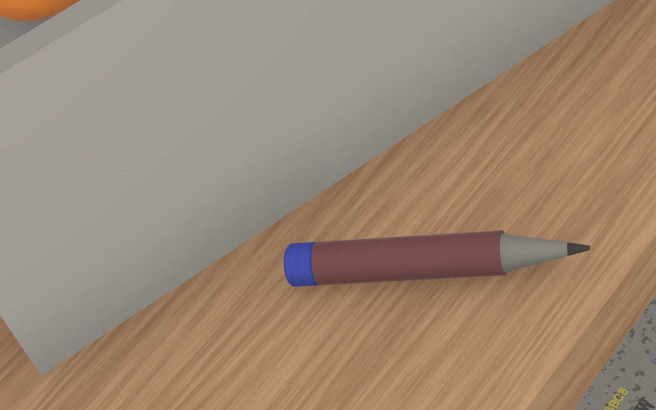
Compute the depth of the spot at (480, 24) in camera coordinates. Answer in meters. 0.573m or so.
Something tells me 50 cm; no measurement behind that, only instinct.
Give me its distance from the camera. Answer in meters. It's roughly 0.573m from the lens.
